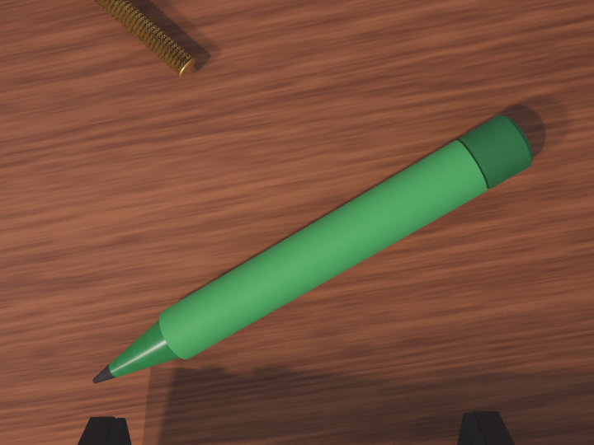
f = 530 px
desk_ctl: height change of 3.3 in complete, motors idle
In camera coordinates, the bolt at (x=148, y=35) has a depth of 4 in.
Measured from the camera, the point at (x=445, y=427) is 5 in away.
